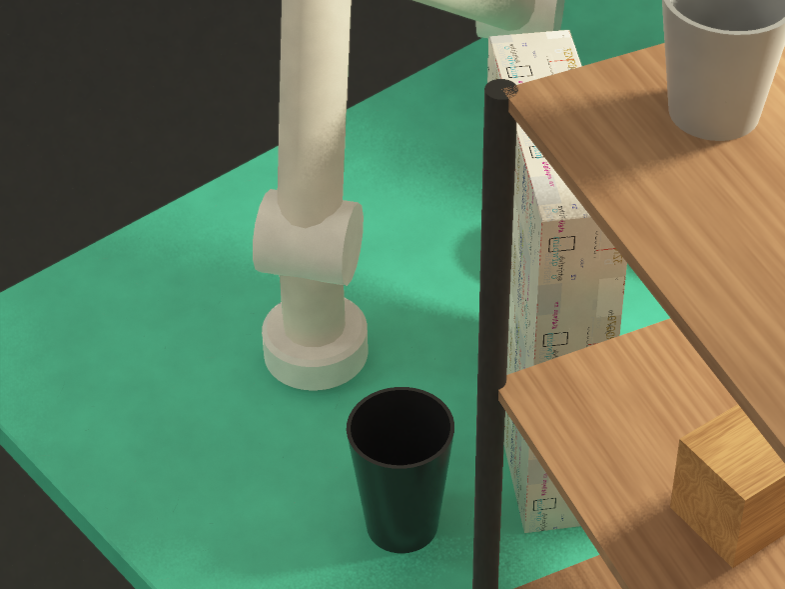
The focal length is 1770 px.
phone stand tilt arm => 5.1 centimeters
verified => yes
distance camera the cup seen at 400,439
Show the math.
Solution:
True size ≈ 12.3 cm
Edges: (400, 387), (400, 552)
Size in the image = 552 - 387 = 165 px
Distance = focal length * true size / size in the image = 1770 * 12.3 / 165 = 131.9 cm
